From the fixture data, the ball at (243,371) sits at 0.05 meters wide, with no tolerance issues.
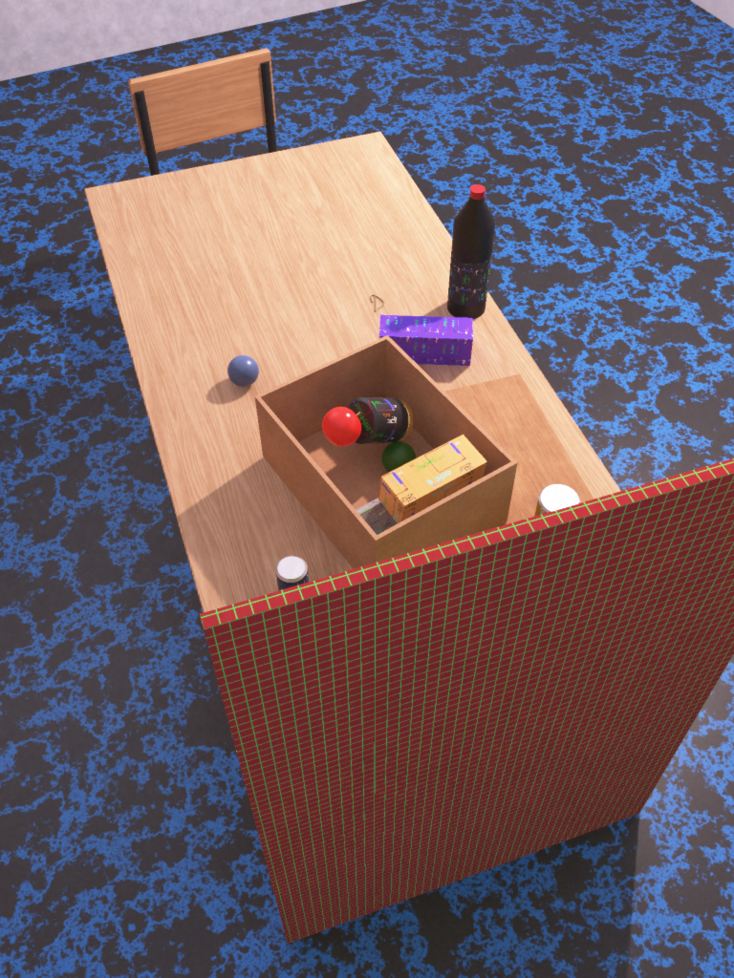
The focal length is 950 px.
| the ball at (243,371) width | 0.05 meters. |
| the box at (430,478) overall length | 0.15 meters. |
